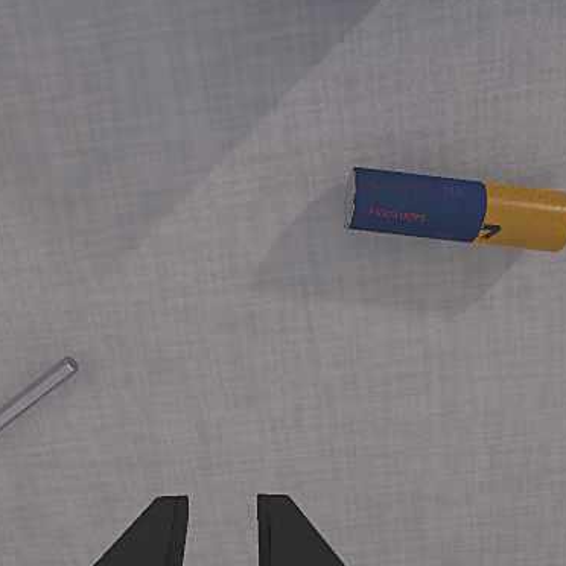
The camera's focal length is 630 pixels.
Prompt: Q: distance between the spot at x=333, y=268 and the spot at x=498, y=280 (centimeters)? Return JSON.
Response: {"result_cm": 4.2}

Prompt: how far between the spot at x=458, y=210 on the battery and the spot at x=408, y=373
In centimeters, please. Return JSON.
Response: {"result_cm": 5}

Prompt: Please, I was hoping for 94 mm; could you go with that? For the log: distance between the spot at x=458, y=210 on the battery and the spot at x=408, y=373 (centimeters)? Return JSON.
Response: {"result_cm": 5}

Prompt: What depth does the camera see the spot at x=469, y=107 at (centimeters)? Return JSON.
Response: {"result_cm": 14.9}

